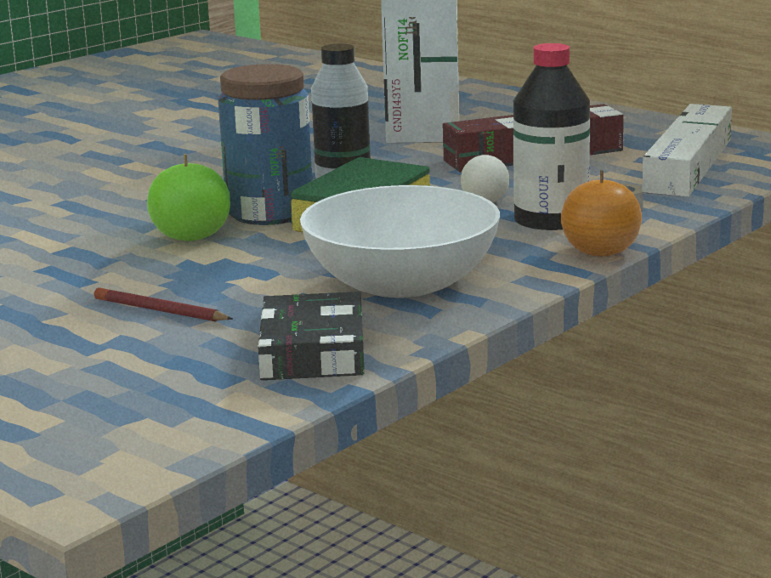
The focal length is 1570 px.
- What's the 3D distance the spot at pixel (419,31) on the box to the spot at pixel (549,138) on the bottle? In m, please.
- ~0.29 m
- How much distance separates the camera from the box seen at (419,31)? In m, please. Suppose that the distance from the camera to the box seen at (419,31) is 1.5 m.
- 1.5 m, as you mentioned.
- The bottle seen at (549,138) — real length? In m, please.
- 0.15 m end to end.
